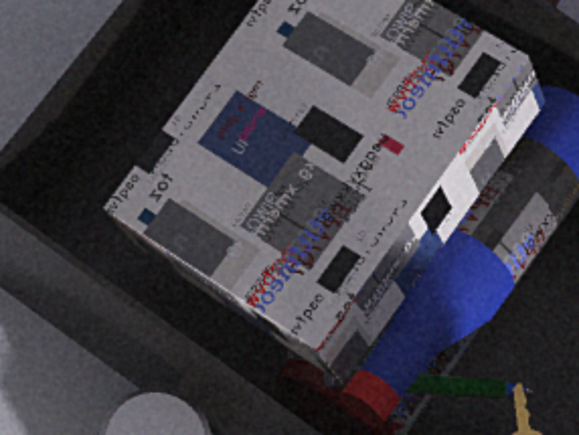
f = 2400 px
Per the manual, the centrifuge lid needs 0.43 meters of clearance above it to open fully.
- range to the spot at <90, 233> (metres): 1.54
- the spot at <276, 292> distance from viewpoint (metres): 1.35
